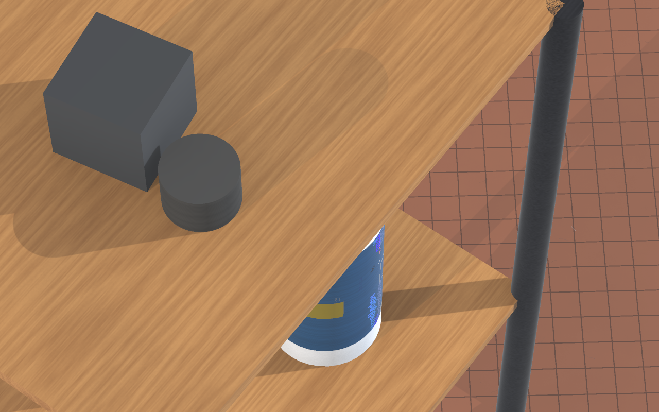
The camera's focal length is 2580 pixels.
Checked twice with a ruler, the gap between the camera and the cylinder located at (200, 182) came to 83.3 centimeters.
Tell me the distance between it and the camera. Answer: 83.3 centimeters
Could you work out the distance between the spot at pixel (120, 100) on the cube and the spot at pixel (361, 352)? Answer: 25.2 centimeters
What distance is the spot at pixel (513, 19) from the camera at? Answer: 88.7 centimeters
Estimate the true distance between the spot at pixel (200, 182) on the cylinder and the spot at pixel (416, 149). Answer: 7.7 centimeters
